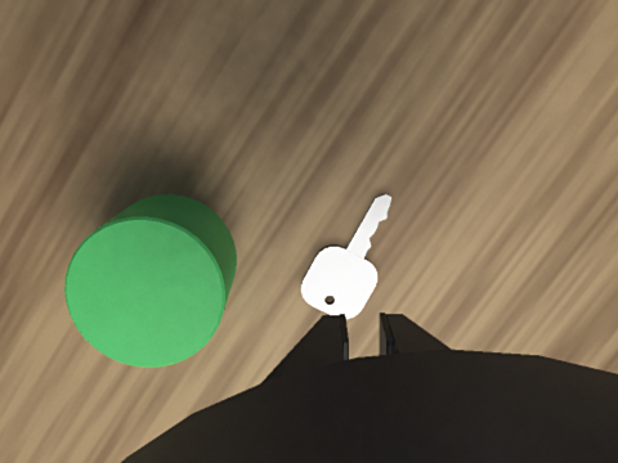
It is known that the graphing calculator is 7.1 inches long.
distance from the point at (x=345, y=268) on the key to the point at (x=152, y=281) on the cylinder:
2.8 inches
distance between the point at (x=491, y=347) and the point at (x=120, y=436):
5.9 inches
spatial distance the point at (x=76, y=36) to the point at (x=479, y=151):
5.6 inches
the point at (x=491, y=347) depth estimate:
8.7 inches
